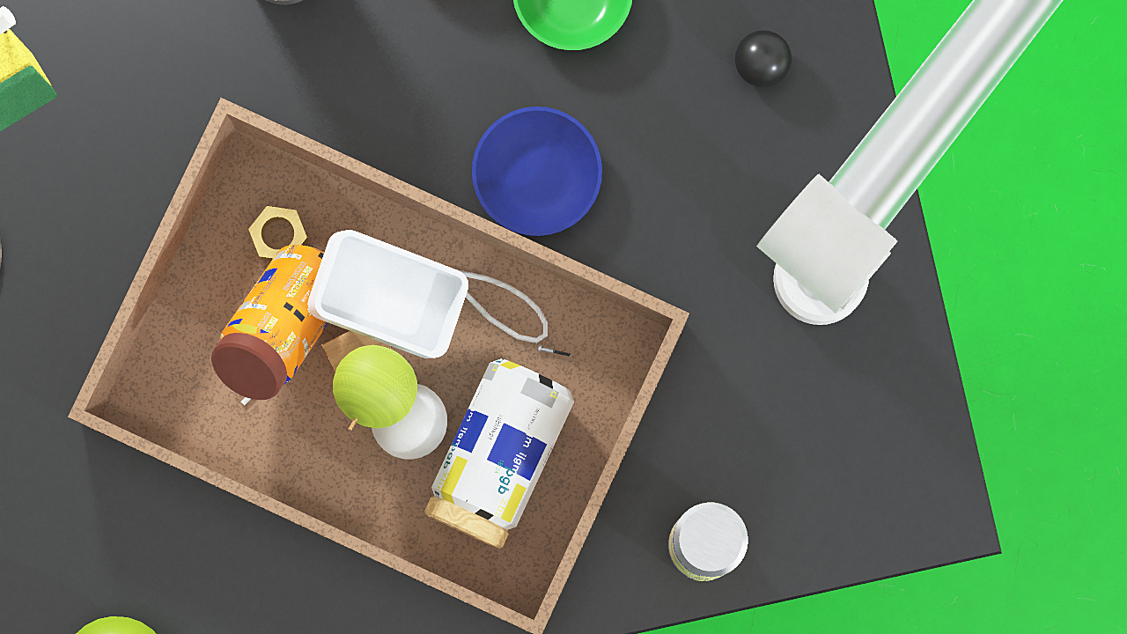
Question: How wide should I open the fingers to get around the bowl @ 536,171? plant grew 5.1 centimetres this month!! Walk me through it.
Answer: Depth: about 256.5 cm
Opposite edges: (491, 125), (582, 216)
Apparent span = sqrt((582 - 491)^2 + (216 - 125)^2) = 129 px
Focal length: about 3410 px
True span = depth * apparent span / focal length = 256.5 * 129 / 3410 = 9.7 cm
